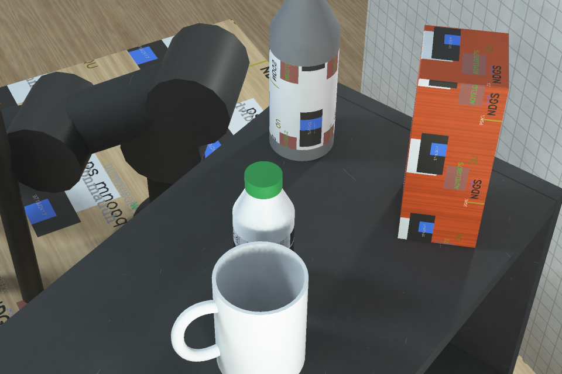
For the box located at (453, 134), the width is 7.1 centimeters.
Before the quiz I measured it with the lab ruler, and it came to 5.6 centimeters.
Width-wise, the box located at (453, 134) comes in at 5.6 centimeters.
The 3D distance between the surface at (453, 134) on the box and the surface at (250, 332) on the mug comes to 18.8 centimeters.
